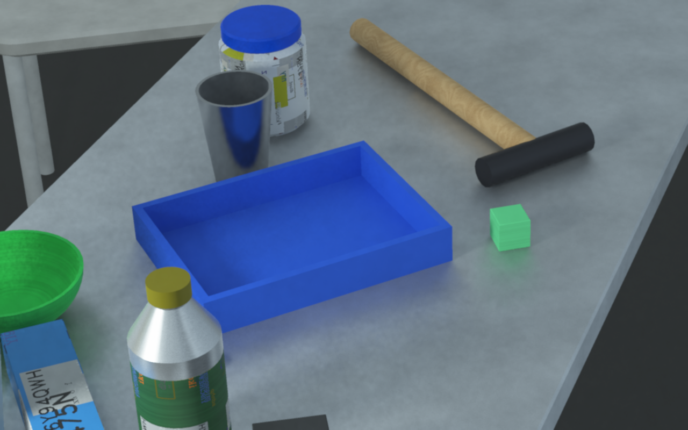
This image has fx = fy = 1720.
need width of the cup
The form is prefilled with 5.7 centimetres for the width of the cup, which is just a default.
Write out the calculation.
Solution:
Depth ≈ 147.3 cm
Edge pixels: (204, 130), (270, 114)
Size in pixels = √((270 − 204)² + (130 − 114)²) = 68 px
Physical size = depth × size in pixels ÷ focal length = 147.3 × 68 ÷ 1720 = 5.8 cm
